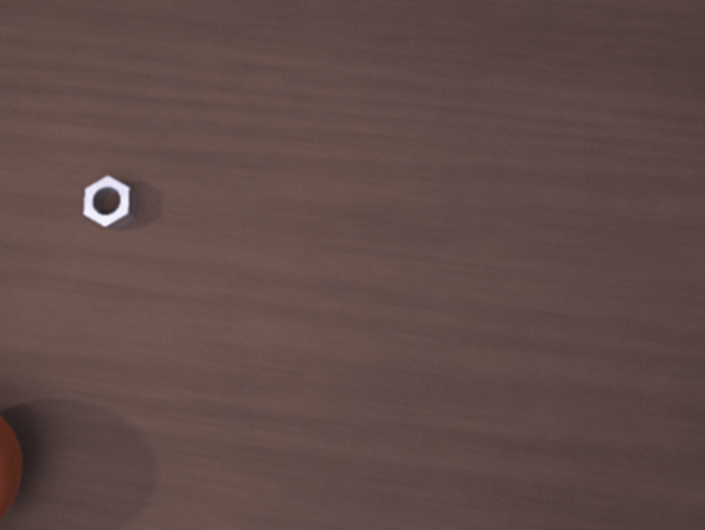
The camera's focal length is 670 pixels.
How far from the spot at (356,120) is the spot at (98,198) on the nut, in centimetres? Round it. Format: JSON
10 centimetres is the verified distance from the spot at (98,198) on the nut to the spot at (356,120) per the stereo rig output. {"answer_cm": 10}
